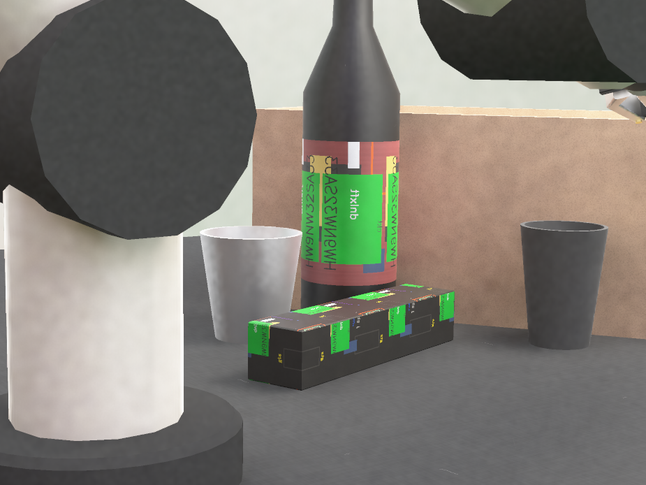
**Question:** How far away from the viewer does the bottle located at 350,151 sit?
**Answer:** 893 mm

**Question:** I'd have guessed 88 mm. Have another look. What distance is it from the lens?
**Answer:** 893 mm

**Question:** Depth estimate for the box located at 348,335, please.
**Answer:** 790 mm

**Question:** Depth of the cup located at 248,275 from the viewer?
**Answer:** 870 mm

